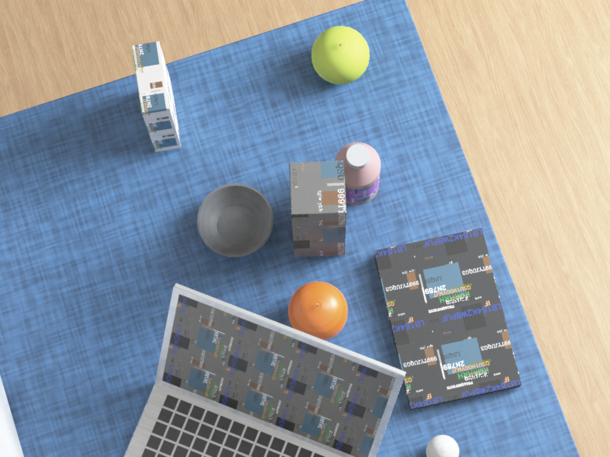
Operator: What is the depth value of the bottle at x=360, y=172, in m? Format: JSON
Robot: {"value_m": 2.05}
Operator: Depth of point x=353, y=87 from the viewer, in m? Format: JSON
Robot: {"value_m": 2.2}
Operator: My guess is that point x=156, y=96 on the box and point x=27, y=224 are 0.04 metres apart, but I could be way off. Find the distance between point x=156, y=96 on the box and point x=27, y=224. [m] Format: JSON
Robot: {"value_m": 0.28}
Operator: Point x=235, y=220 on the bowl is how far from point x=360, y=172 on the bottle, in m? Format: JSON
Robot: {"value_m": 0.2}
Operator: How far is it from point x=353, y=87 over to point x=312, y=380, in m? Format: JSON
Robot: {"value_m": 0.45}
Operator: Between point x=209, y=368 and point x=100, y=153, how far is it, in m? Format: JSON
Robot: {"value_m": 0.36}
